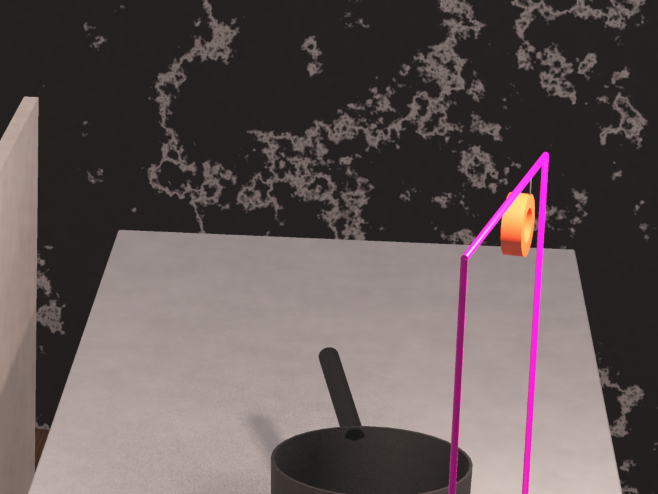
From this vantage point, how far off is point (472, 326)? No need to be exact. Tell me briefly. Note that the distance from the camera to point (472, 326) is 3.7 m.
Along the camera's viewing axis, point (472, 326) is 3.7 m out.
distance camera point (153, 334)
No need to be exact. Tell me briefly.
Point (153, 334) sits 3.6 m from the camera.
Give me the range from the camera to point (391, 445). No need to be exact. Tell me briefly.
The distance between the lens and point (391, 445) is 3 m.
